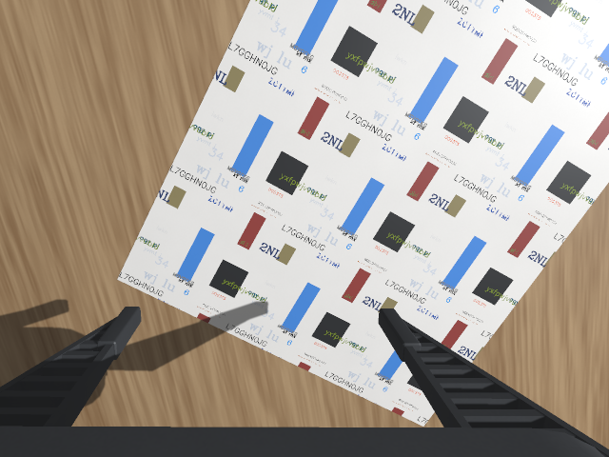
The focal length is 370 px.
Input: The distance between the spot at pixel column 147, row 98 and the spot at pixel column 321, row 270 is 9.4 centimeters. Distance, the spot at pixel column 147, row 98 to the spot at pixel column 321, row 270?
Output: 9.4 centimeters
